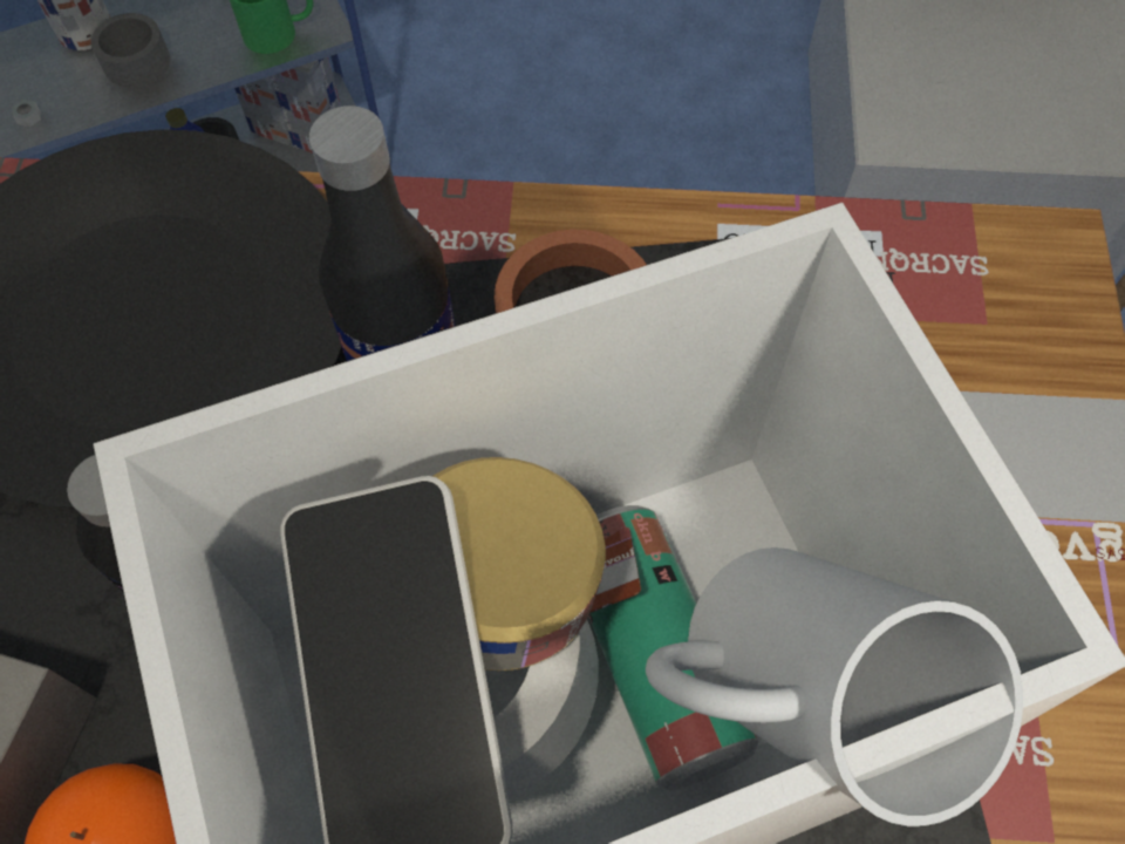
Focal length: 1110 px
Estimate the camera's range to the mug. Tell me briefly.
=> Along the camera's viewing axis, the mug is 13.6 inches out.
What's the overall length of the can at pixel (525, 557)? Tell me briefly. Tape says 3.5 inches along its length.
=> Along its longest axis, the can at pixel (525, 557) measures 3.5 inches.
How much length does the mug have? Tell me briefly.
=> The longest visible dimension of the mug is 5 inches.
